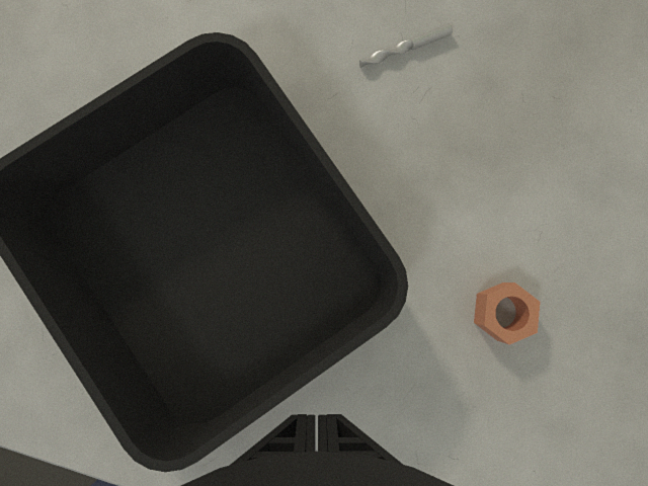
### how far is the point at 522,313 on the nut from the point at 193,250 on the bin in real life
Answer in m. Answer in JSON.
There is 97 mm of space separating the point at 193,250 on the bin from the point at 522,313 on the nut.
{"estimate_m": 0.097}

